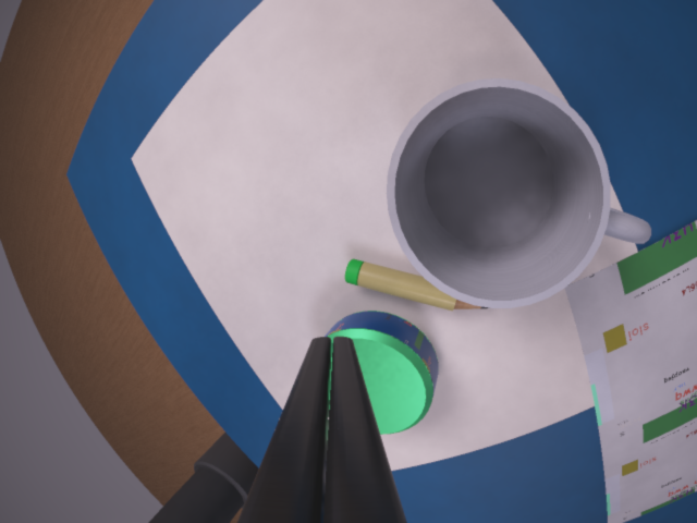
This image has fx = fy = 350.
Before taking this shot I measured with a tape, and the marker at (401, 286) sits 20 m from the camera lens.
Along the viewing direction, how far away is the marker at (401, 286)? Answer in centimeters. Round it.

Roughly 20 cm. The 20 m figure must have the wrong number or unit.

